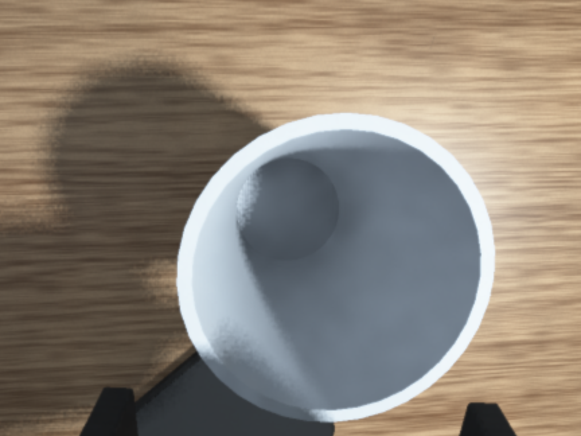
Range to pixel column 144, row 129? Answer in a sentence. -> Pixel column 144, row 129 sits about 18 cm away.
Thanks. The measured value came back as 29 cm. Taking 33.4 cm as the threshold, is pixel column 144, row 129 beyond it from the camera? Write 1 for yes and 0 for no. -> 0
